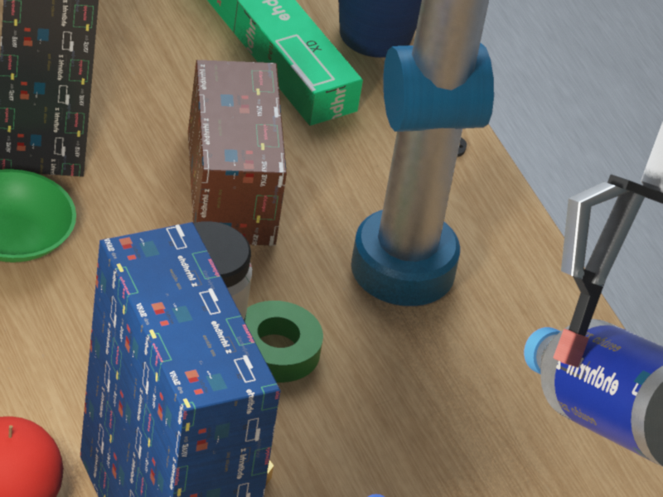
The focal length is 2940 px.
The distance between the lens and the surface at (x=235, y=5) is 242 centimeters.
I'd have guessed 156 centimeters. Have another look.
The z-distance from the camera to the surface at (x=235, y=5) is 242 centimeters.
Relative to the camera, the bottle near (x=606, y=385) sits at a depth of 172 centimeters.
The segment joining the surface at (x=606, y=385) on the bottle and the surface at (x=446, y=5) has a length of 42 centimeters.
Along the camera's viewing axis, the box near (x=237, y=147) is 222 centimeters out.
